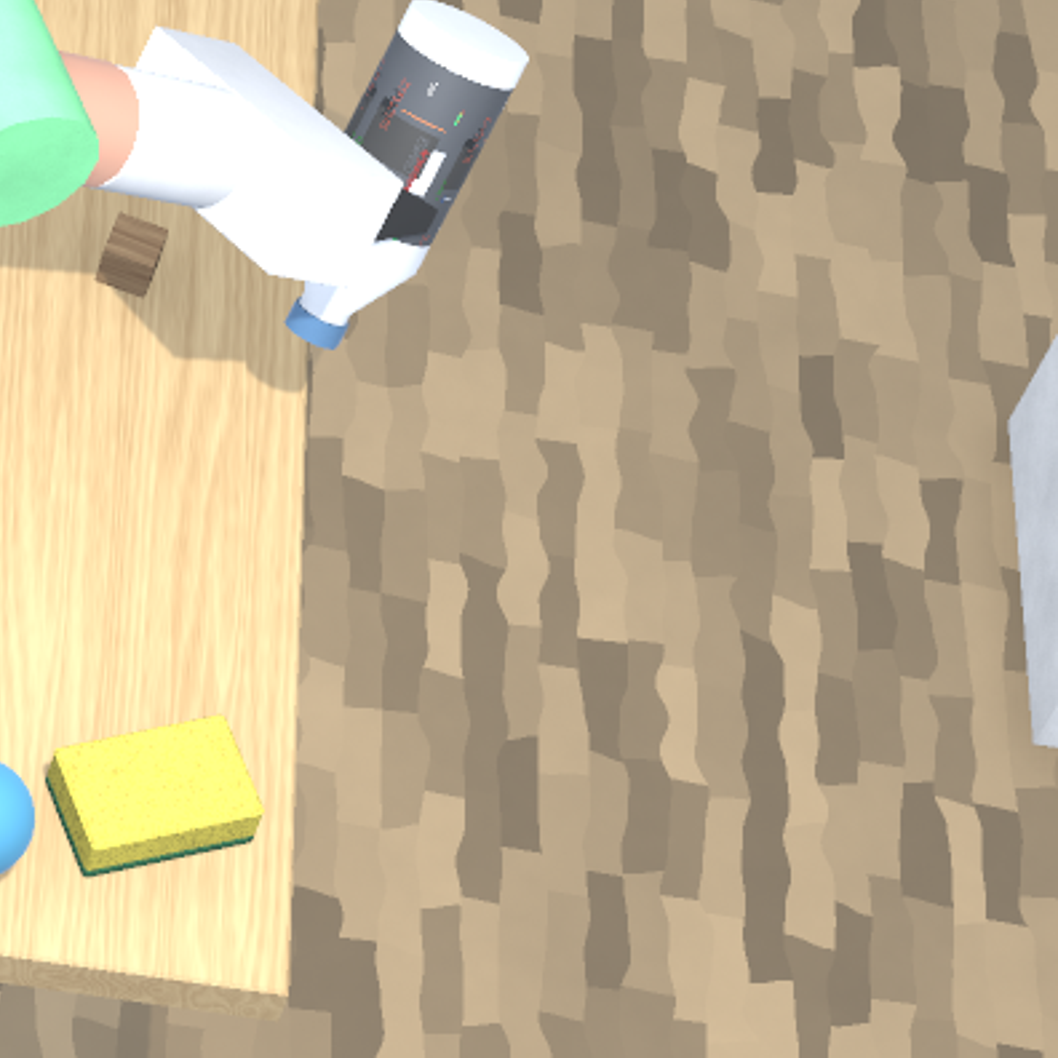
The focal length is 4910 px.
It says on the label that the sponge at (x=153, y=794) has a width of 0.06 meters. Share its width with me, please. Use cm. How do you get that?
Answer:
Physical span = 6.0 cm (from the question)
So the width is 6.0 cm.
